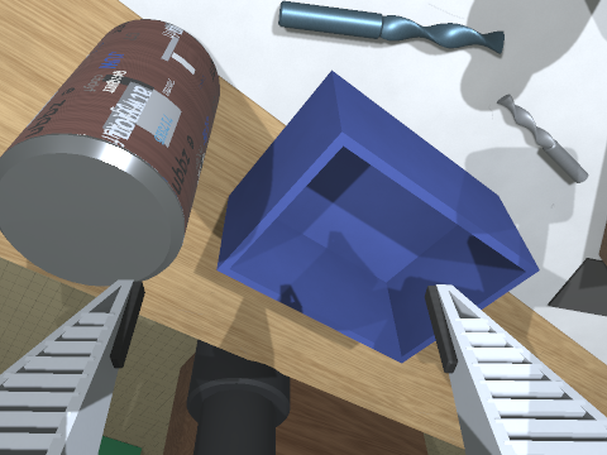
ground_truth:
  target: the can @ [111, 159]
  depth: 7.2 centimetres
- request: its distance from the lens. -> It's 7.2 centimetres.
